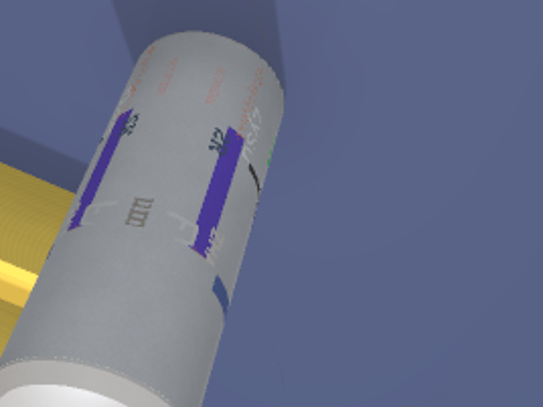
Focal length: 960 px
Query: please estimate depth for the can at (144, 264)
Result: About 24.8 centimetres.
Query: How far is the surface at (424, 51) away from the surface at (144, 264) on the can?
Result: About 11.7 centimetres.
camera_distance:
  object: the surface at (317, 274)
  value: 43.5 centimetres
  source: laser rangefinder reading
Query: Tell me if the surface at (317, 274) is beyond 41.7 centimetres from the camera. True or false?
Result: True.
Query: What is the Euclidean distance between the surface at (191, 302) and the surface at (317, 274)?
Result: About 16.8 centimetres.
